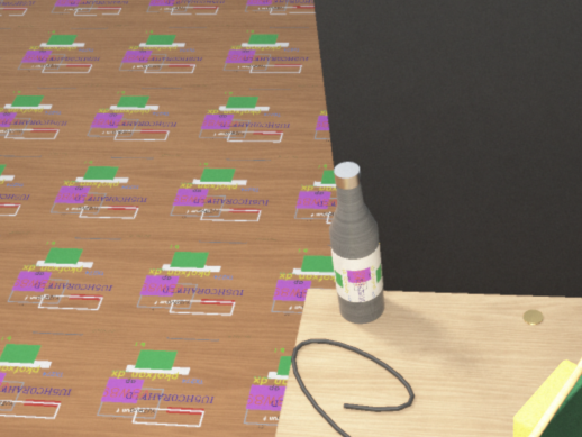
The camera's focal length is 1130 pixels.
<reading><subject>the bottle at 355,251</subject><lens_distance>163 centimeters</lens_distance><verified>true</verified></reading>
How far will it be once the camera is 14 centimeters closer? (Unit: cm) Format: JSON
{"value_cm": 149}
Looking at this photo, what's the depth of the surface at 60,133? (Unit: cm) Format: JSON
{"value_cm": 368.2}
